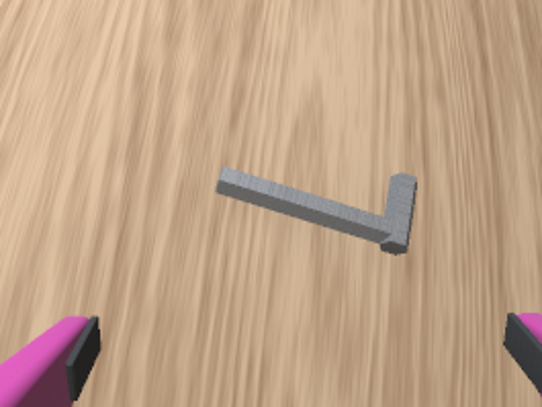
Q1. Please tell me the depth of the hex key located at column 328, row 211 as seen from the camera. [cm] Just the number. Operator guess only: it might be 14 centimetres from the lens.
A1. 18.3

